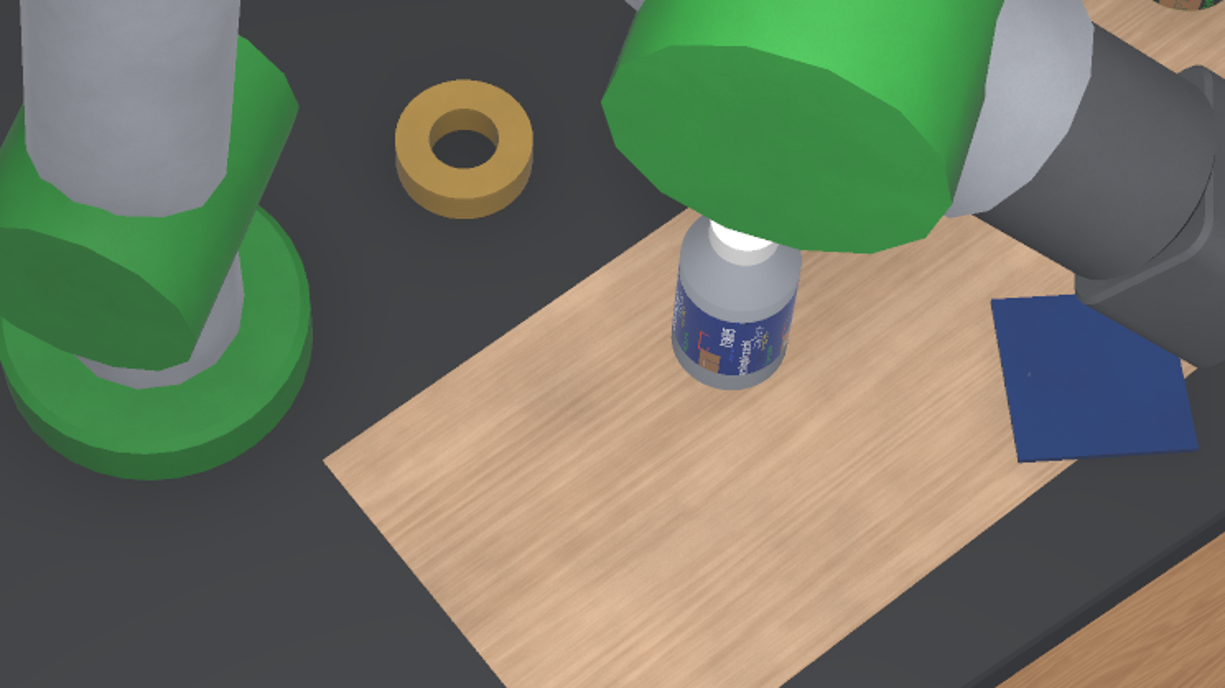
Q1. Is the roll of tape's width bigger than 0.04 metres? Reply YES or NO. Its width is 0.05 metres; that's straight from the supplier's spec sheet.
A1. YES

